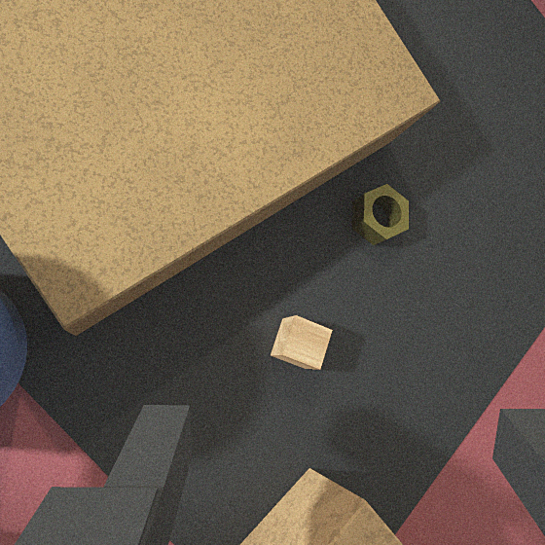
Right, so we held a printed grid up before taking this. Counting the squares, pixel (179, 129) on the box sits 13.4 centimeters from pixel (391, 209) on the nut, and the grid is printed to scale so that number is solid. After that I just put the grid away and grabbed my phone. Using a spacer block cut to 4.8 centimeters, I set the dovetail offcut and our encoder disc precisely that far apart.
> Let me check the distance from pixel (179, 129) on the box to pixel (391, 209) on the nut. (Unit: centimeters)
13.4 centimeters.
